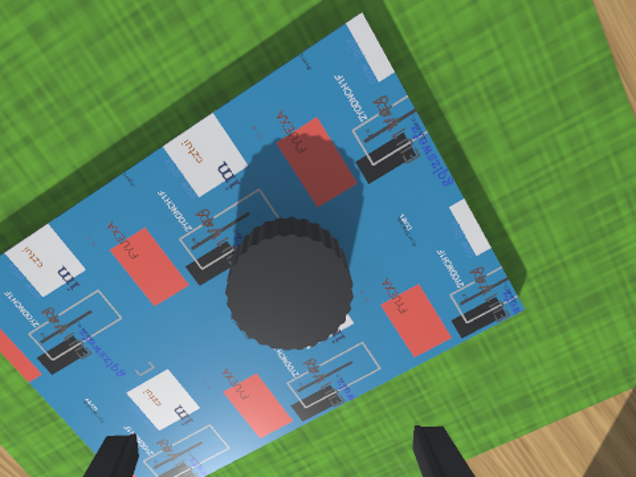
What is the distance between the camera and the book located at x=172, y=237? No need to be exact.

22 cm

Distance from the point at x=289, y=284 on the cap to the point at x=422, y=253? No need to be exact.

6 cm

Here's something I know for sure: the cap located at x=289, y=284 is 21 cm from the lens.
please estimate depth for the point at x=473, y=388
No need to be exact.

27 cm

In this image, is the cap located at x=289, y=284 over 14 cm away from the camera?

yes

